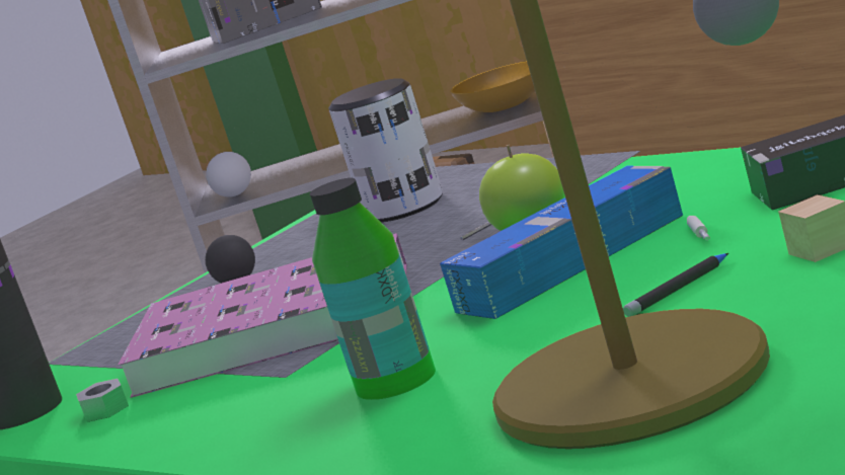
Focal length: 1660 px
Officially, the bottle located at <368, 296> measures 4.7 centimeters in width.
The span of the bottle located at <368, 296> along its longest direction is 12.6 centimeters.
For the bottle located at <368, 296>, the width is 4.7 centimeters.
